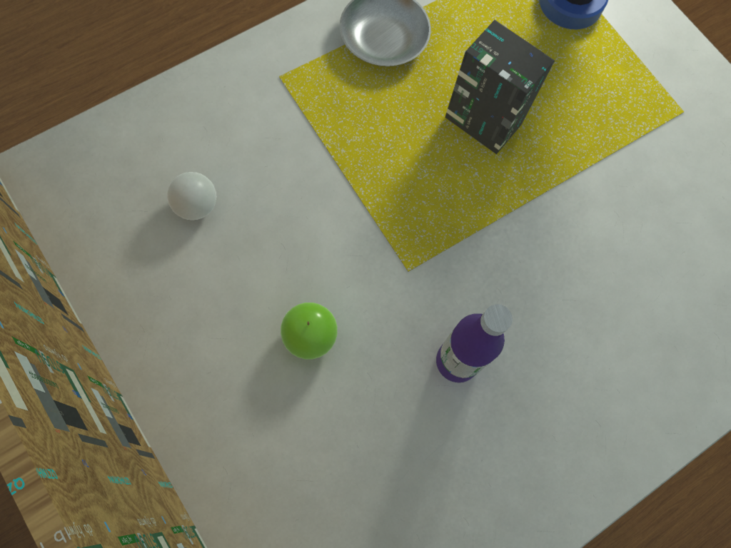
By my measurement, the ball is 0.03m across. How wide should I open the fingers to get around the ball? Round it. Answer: The answer is 0.03m.
